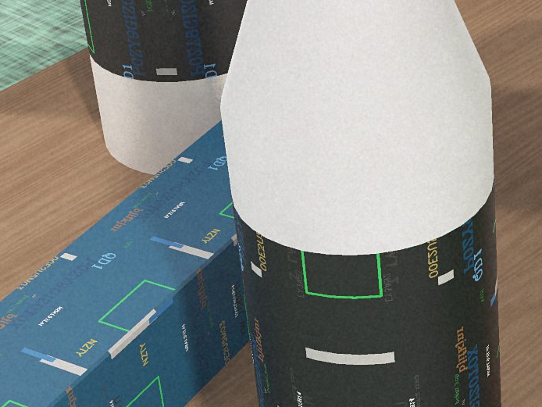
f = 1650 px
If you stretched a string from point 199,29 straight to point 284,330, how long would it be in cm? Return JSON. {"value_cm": 22.4}
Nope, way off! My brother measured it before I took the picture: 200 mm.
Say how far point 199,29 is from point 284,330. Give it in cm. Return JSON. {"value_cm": 20}
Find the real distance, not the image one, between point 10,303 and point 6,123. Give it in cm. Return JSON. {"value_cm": 16.8}
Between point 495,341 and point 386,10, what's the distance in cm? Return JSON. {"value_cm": 8.5}
